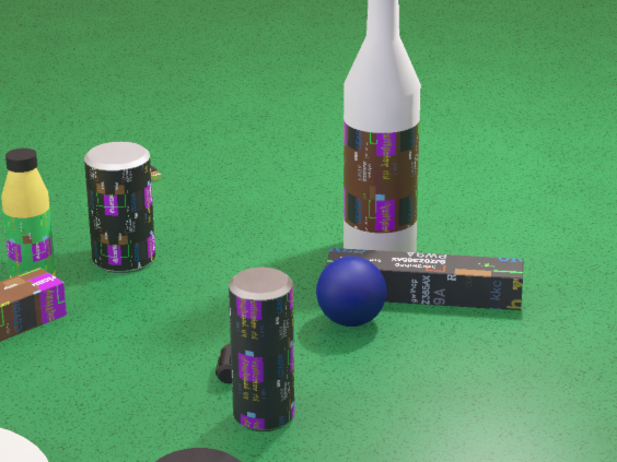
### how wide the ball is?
0.06 m wide.

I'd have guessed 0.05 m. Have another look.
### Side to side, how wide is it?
0.06 m or so.

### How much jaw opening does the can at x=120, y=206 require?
It measures about 0.07 m.

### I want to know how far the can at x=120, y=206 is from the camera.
Around 1.5 m.

